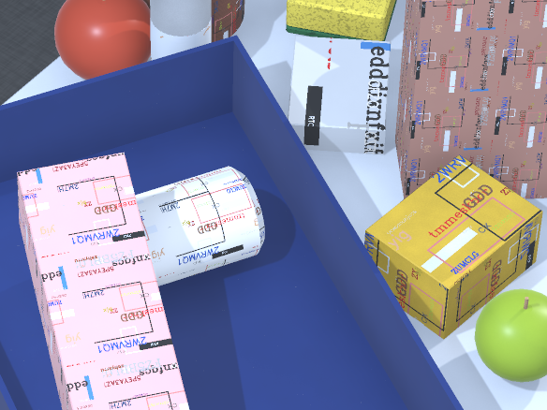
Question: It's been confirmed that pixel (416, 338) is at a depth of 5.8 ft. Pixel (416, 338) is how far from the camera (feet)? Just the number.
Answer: 5.8

